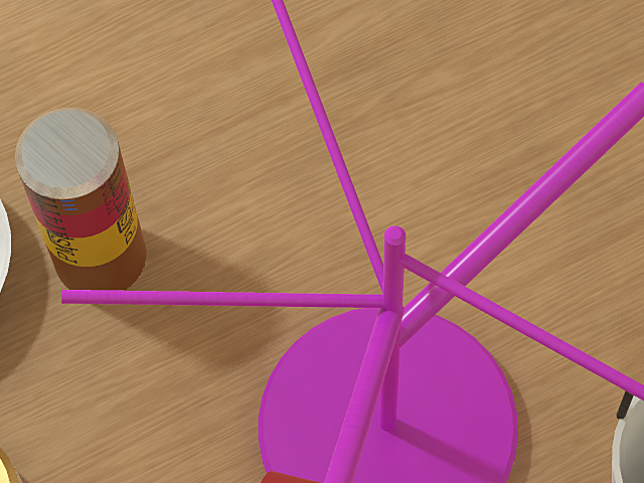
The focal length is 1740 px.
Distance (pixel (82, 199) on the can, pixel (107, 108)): 0.178 metres.
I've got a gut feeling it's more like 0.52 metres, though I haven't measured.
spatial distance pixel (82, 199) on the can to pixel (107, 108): 0.178 metres.
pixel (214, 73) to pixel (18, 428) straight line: 0.248 metres.
